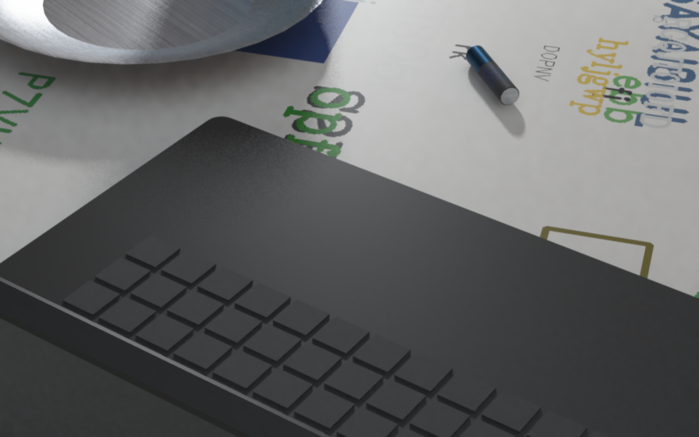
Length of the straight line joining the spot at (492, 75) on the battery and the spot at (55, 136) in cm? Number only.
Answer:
21.5
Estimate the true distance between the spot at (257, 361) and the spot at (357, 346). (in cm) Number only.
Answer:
3.9
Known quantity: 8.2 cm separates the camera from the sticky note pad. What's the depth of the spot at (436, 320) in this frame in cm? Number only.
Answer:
63.3
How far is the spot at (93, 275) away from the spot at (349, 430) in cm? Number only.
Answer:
13.9
